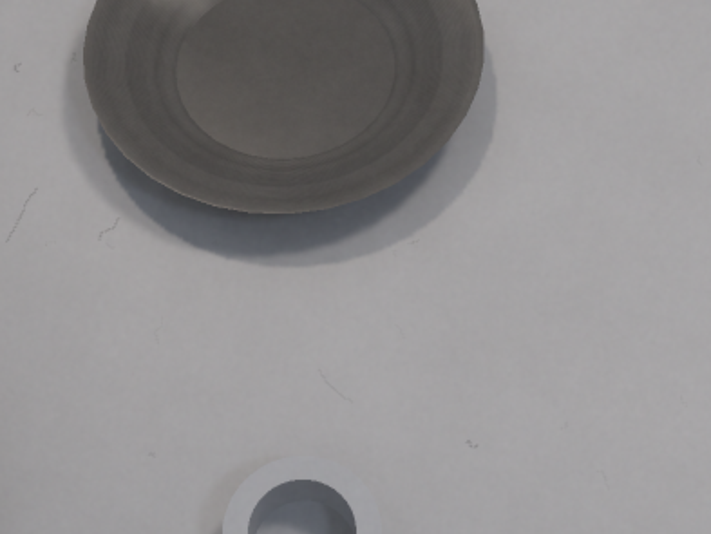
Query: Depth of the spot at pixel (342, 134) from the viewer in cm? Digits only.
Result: 50.1
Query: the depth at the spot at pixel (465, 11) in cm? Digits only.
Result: 50.9
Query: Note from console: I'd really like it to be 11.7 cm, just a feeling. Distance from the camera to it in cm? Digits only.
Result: 50.9
